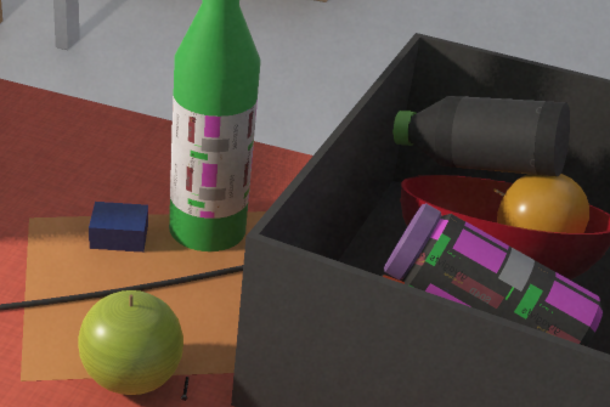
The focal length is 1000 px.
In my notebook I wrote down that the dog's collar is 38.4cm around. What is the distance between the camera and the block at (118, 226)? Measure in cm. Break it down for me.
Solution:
True span ≈ 5.5 cm
Edges: (89, 224), (147, 228)
Span in the image = √((147 - 89)² + (228 - 224)²) = 58 px
Depth = focal length · true span / span in the image = 1000 · 5.5 / 58 = 94.8 cm
